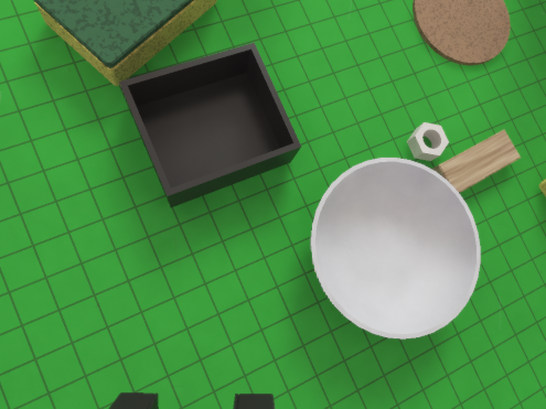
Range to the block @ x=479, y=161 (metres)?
0.336 m.
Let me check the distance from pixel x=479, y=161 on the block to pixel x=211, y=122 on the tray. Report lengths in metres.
0.216 m.
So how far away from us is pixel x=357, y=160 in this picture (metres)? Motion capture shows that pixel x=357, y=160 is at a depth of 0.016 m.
I think there's been a mix-up: it looks like 0.332 m, not 0.016 m.
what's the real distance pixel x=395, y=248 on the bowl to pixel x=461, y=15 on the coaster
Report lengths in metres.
0.223 m.
